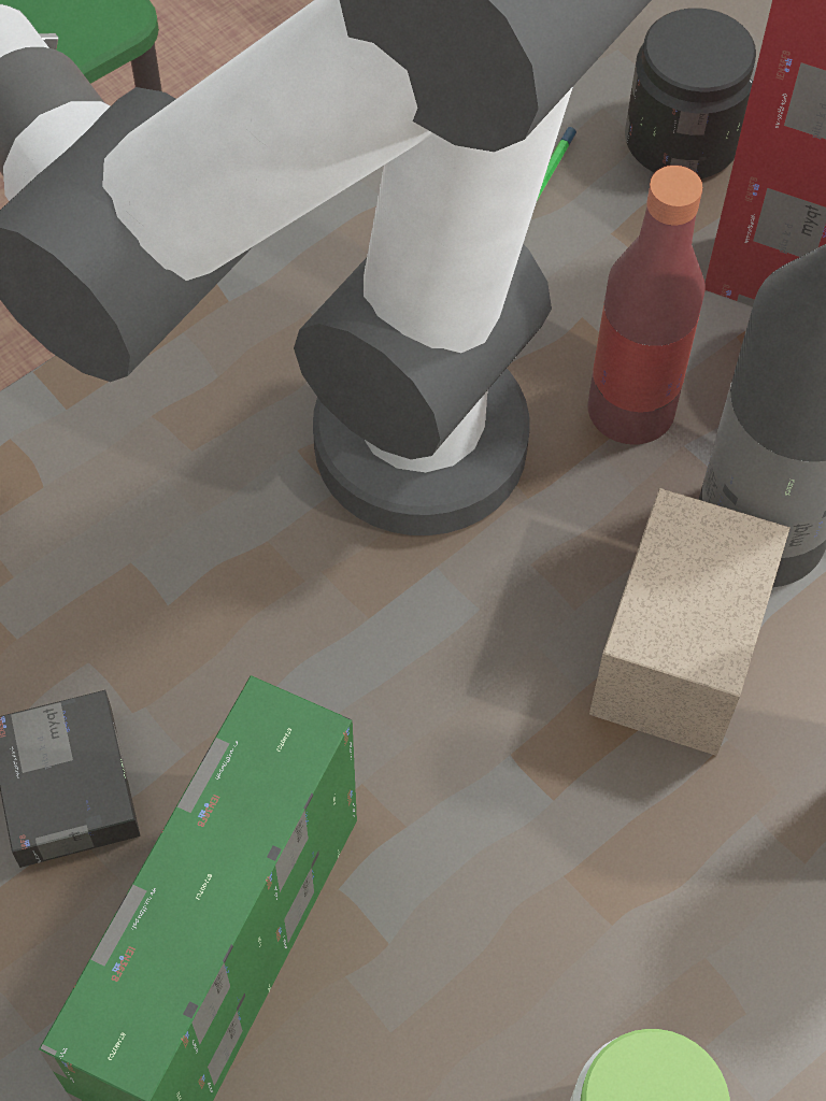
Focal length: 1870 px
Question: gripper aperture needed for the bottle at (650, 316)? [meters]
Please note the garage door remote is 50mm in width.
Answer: 0.059

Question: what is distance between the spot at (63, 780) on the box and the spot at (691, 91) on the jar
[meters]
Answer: 0.63

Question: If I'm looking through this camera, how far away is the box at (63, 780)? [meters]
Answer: 1.112

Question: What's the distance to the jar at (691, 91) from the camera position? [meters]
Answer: 1.293

